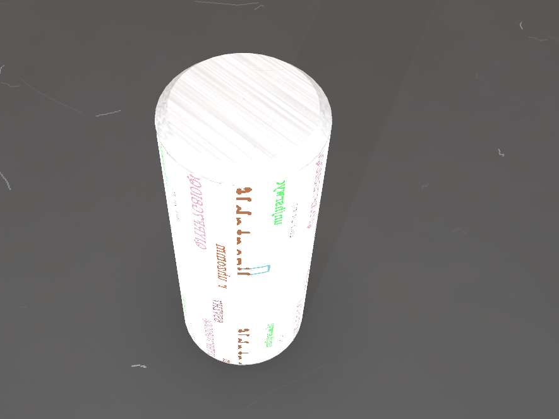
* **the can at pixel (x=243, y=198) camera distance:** 8 inches.
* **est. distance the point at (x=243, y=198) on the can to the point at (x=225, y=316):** 3 inches.
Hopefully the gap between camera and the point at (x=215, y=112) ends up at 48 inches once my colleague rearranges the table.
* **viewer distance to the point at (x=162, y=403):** 11 inches.
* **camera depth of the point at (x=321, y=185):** 9 inches.
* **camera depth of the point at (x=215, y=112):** 8 inches.
